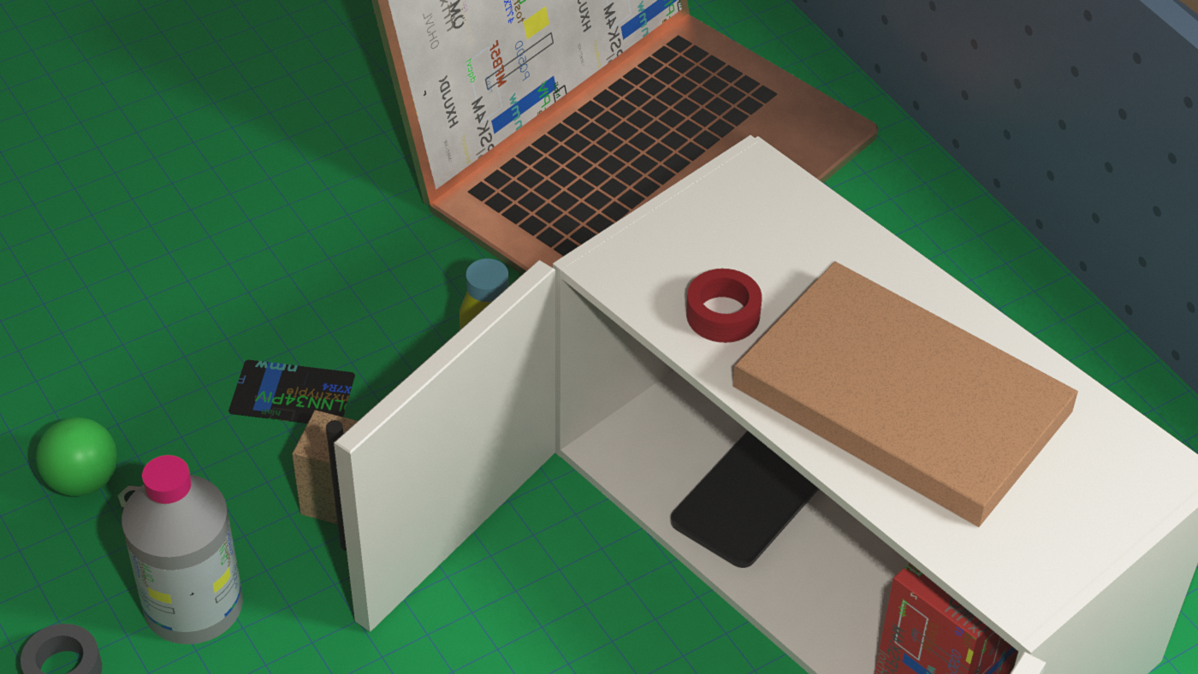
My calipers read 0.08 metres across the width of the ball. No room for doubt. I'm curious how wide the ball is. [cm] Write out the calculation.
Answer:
Real size = 8.0 cm (as stated)
Answer: 8.0 cm
